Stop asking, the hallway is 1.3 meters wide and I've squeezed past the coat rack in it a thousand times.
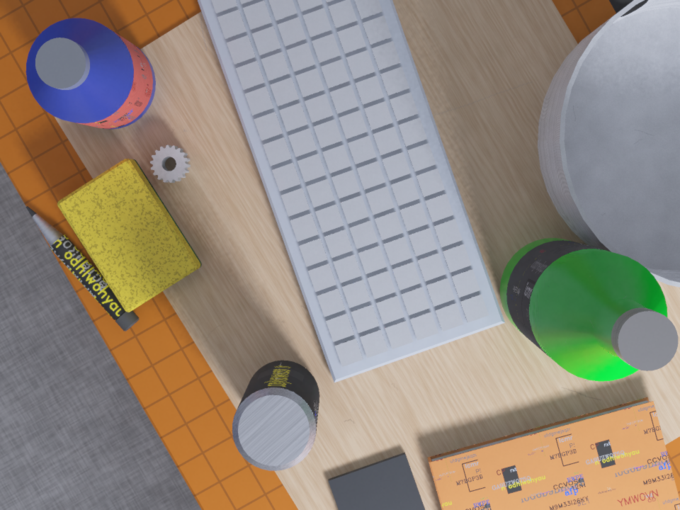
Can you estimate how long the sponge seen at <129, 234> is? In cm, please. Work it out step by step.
Depth ≈ 92.3 cm
Edges: (94, 179), (164, 289)
Apparent span = √((164 - 94)² + (289 - 179)²) = 130 px
Focal length ≈ 1320 px
Actual span = depth × apparent span / focal length = 92.3 × 130 / 1320 = 9.1 cm
